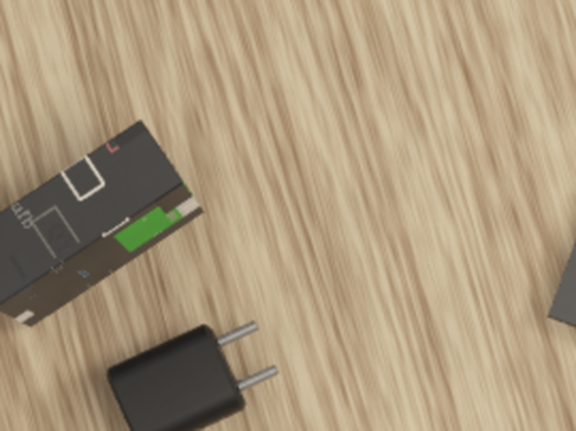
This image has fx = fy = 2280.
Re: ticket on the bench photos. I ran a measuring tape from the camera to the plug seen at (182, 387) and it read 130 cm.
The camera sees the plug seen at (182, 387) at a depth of 130 cm.
